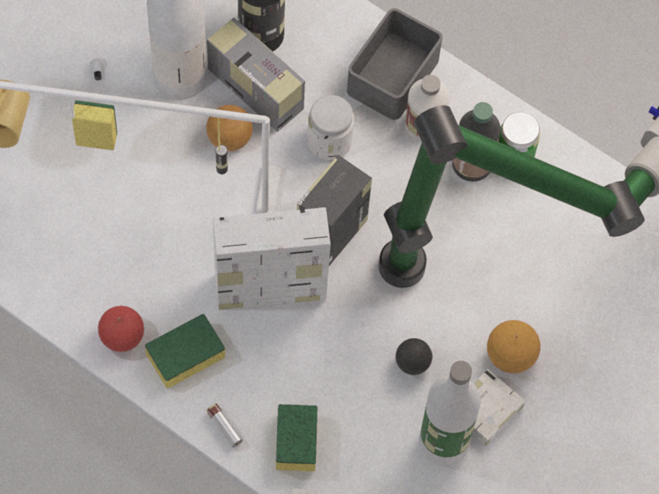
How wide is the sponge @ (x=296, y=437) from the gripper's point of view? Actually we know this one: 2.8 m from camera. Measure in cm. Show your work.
Distance ≈ 280.0 cm (as stated)
Opposite edges: (277, 437), (316, 438)
Span in pixels = √((316 − 277)² + (438 − 437)²) = 39 px
Focal length ≈ 2150 px
True span = distance × span in pixels / focal length = 280.0 × 39 / 2150 = 5.1 cm
